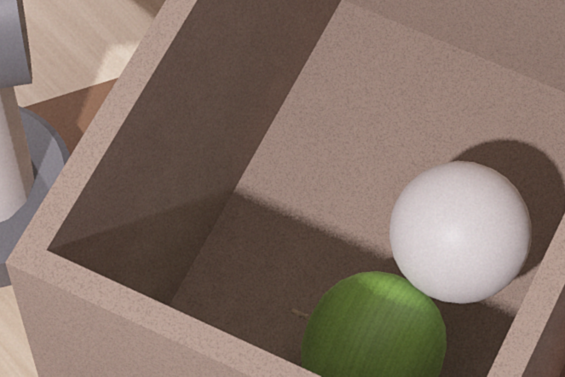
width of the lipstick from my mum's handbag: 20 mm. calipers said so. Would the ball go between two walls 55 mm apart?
No
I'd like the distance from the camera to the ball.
The camera is separated from the ball by 976 mm.
